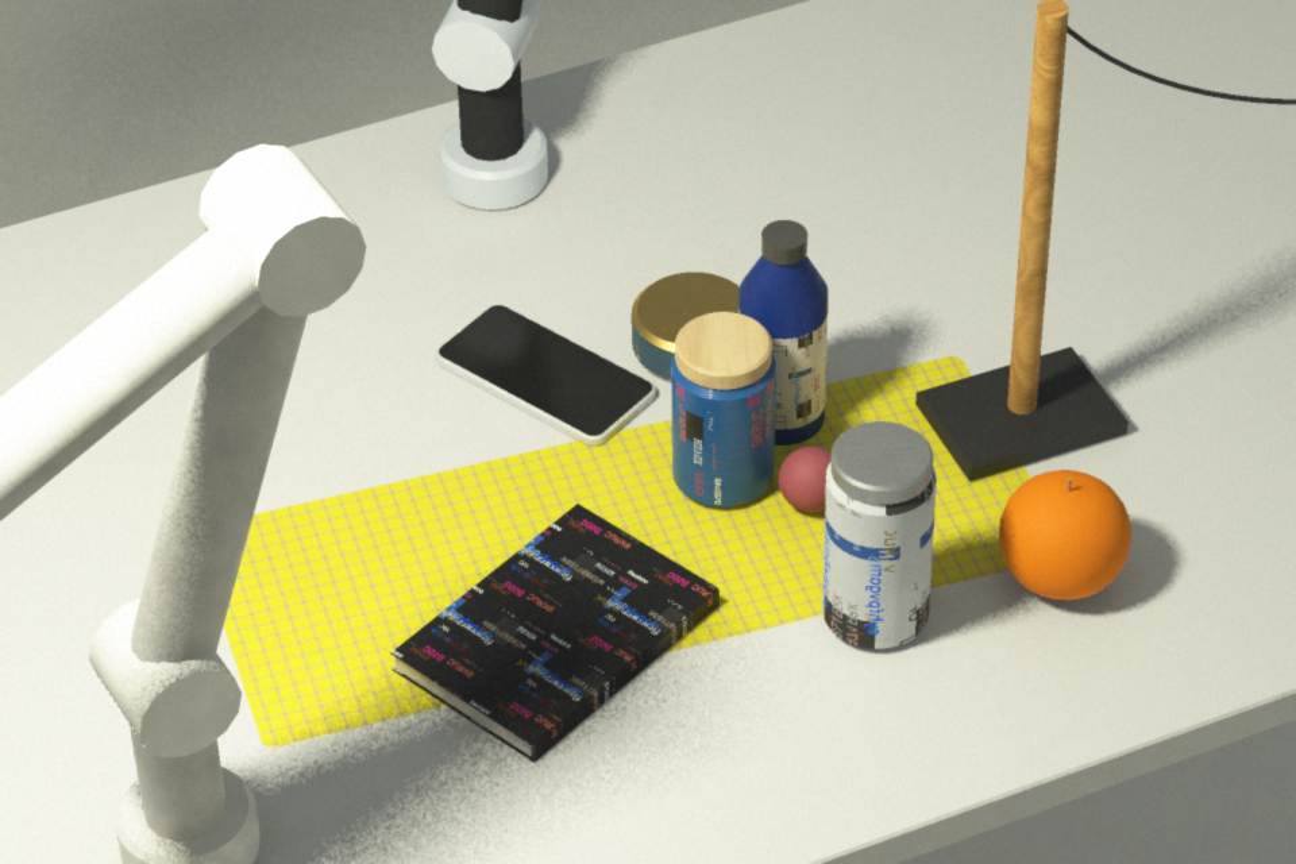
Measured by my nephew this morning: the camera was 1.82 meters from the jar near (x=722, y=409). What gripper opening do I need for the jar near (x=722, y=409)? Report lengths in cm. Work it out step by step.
Distance = 182.0 cm (as stated)
Endpoints: (671, 409), (774, 409)
Size in the image = 774 - 671 = 103 px
Focal length ≈ 3650 px
Real size = distance · size in the image / focal length = 182.0 · 103 / 3650 = 5.1 cm
